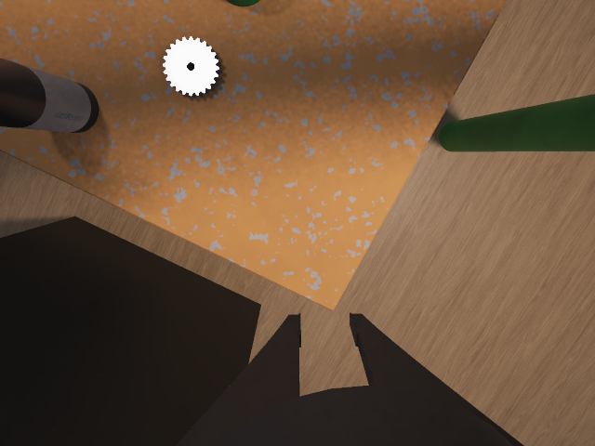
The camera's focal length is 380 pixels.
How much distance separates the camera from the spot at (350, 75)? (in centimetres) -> 37.5 cm
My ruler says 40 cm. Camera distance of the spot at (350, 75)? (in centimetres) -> 40 cm
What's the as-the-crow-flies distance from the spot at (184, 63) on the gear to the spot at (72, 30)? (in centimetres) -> 12.2 cm
